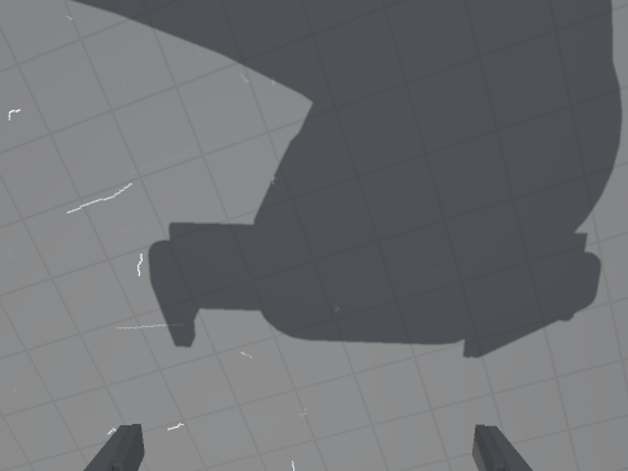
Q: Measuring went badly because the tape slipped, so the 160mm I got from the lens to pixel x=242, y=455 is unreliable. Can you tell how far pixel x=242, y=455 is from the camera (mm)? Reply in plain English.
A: The camera is 171mm from pixel x=242, y=455.
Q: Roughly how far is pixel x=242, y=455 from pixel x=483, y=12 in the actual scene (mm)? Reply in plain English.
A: About 151mm apart.
